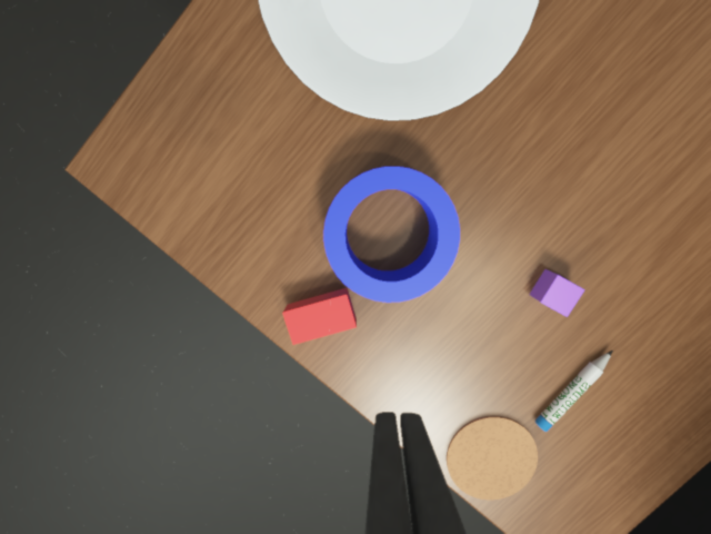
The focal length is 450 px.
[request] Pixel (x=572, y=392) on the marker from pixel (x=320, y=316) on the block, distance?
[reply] Just about 25 cm.
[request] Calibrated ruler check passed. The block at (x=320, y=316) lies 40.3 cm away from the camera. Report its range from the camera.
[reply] The depth is 40.3 cm.
